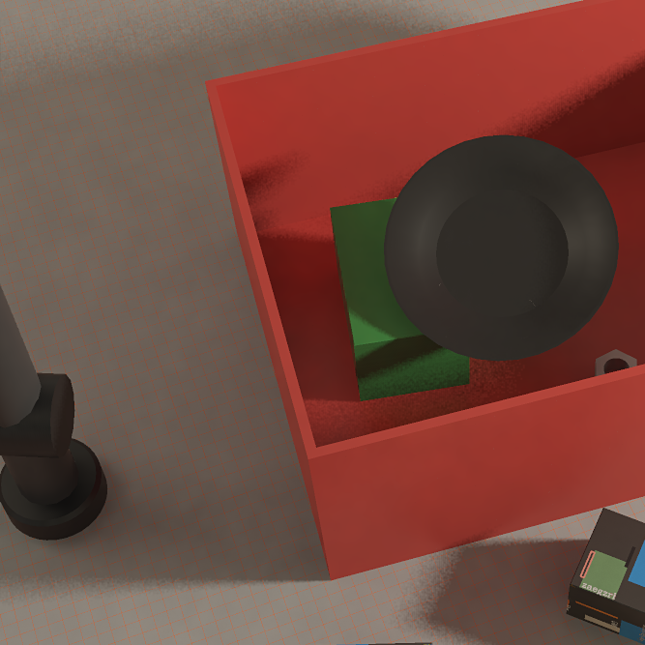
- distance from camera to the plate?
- 4.7 ft
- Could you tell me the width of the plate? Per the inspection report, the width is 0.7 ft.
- 0.7 ft
